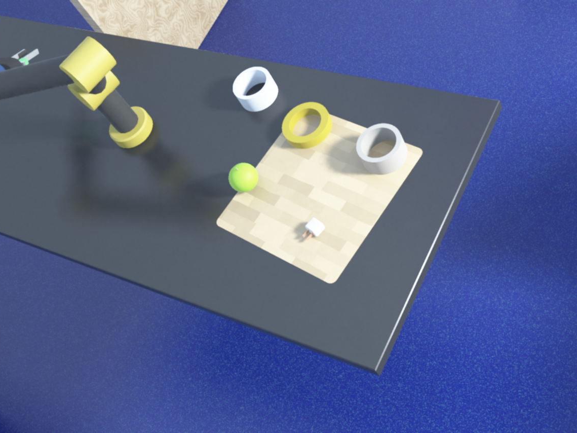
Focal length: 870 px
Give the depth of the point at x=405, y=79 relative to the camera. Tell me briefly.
Approximately 2.95m.
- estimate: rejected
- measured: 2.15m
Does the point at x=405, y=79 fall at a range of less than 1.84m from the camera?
No.
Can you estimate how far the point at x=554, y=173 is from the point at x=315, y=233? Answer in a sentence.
It comes to 0.79m.
